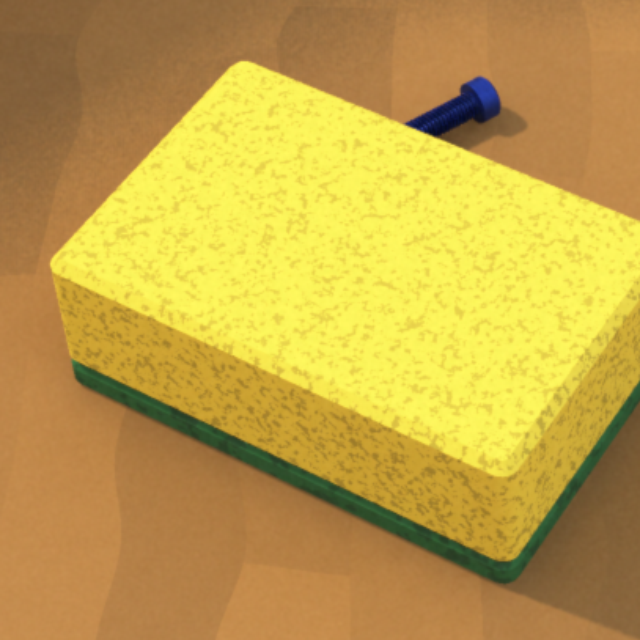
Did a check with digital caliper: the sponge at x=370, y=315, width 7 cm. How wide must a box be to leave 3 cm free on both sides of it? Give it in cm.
13

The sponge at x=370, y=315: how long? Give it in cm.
10.4

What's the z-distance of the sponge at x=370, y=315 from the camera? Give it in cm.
44.2

